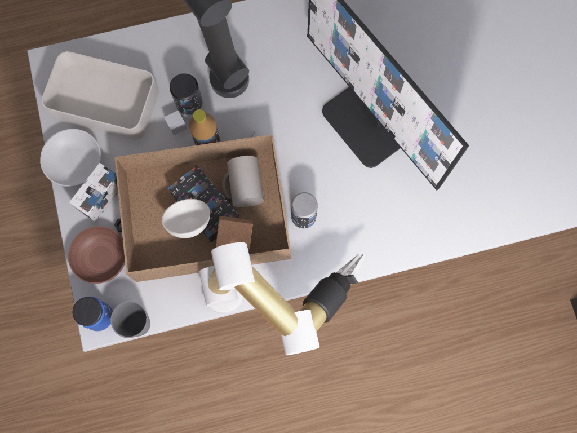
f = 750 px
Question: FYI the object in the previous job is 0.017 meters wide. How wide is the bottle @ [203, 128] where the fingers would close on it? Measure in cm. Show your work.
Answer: Depth ≈ 184.1 cm
Opposite edges: (190, 130), (215, 123)
Size in pixels = √((215 − 190)² + (130 − 123)²) = 26 px
Real size = depth × size in pixels / focal length = 184.1 × 26 / 750 = 6.4 cm
